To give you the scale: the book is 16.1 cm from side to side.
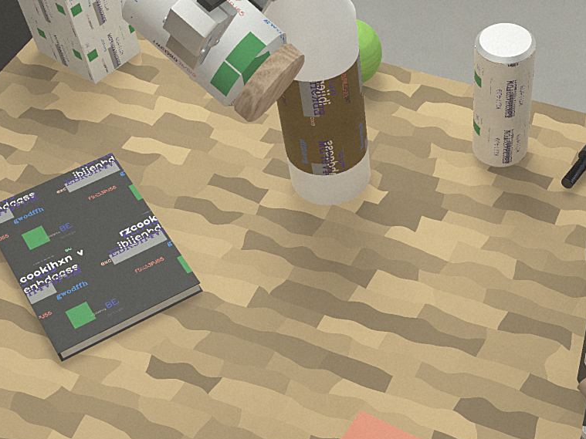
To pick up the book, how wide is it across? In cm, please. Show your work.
Physical size ≈ 16.1 cm (your figure)
Answer: 16.1 cm
